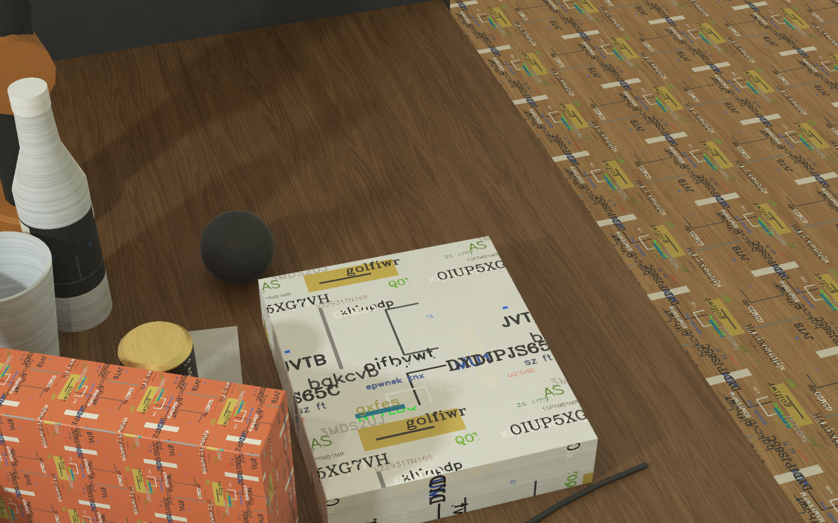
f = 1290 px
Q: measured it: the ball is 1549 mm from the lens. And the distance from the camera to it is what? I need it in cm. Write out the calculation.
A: Distance from the camera = 154.9 cm (from the question)
So the depth is 154.9 cm.
